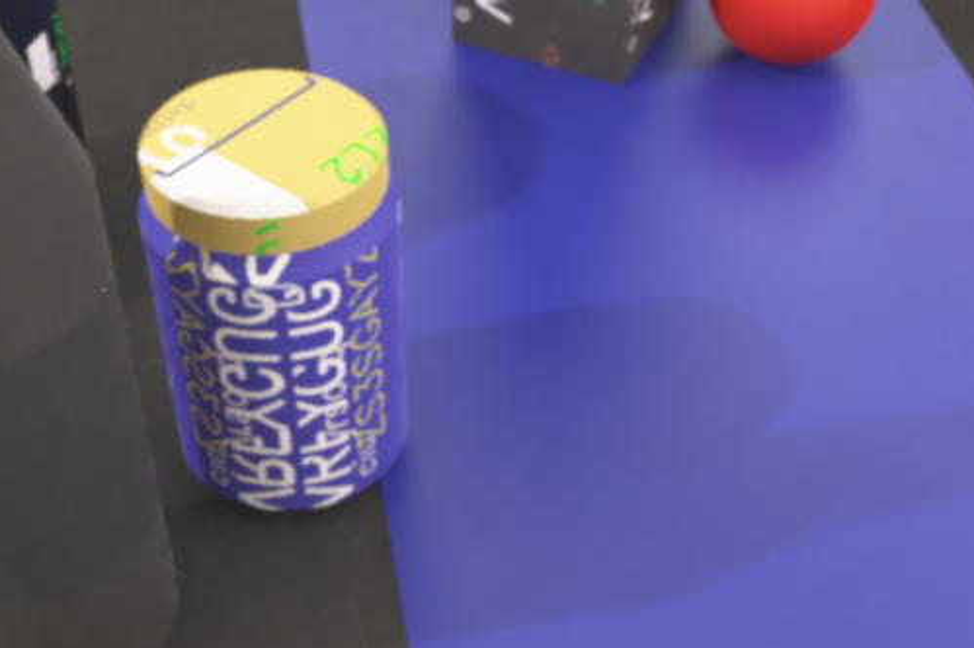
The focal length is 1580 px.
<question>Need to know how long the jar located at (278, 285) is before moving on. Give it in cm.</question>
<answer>11.7 centimeters.</answer>
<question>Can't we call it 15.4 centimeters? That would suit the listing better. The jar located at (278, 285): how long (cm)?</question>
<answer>11.7 centimeters.</answer>
